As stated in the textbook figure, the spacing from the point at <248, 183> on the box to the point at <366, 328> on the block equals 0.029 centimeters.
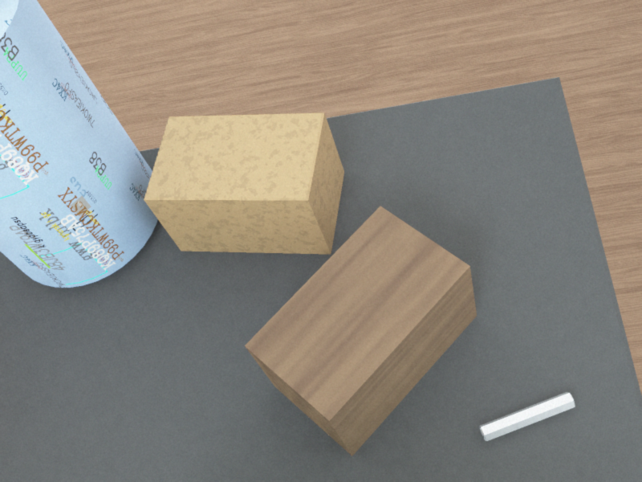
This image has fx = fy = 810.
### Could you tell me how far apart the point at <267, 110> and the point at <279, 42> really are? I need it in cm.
18 centimeters

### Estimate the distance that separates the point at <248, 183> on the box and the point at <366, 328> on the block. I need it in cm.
Roughly 7.9 centimeters. The 0.029 centimeters figure must have the wrong number or unit.

